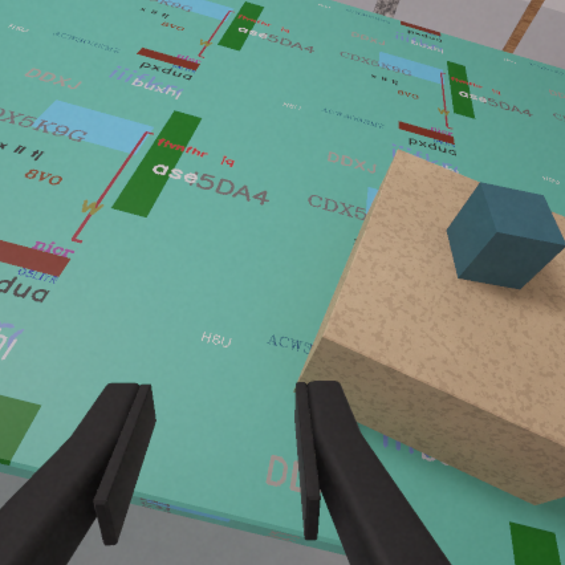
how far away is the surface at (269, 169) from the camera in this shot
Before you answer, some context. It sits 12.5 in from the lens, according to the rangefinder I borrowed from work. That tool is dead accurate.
12.5 in from the camera.
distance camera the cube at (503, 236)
7.2 in from the camera.
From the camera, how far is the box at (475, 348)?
Depth: 7.2 in.
